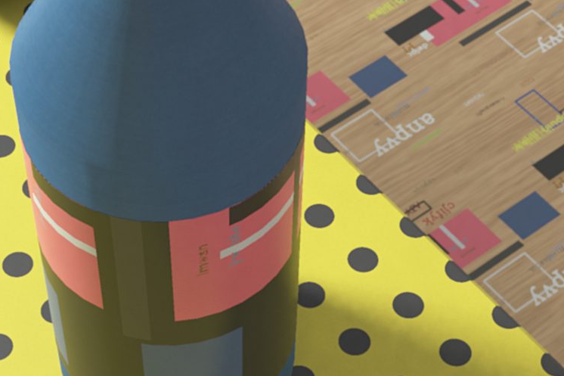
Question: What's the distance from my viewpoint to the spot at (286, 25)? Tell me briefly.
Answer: 14.3 inches from the camera.

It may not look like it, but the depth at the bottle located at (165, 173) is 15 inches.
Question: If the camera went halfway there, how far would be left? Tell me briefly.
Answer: It works out to 7.5 inches.

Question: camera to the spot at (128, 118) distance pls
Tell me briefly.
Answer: That's 14.8 inches.

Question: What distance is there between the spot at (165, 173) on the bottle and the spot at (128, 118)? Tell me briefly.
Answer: I get 0.6 inches.

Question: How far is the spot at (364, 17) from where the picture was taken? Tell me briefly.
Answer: 68.9 inches from the camera.

